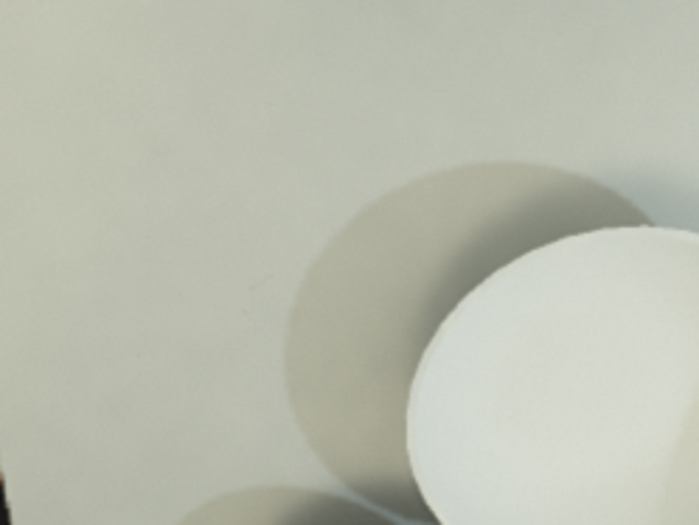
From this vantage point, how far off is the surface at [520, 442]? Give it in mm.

about 383 mm

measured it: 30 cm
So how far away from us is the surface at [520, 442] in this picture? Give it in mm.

300 mm

